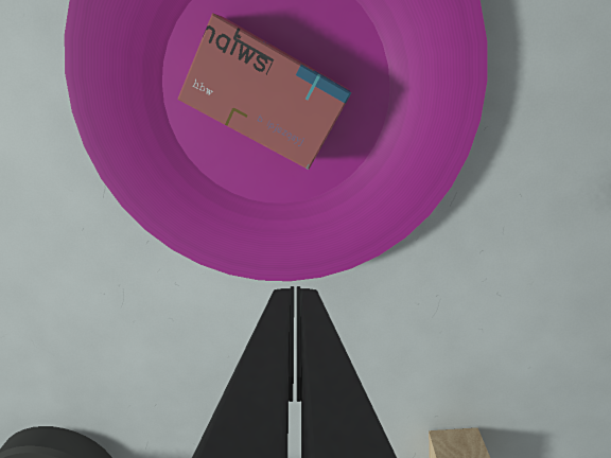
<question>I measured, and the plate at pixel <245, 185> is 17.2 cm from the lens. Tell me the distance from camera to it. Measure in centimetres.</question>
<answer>17.2 cm</answer>
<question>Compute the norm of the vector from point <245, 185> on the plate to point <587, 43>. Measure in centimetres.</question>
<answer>Approximately 12.9 cm</answer>
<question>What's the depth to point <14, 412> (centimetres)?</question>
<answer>Approximately 22.4 cm</answer>
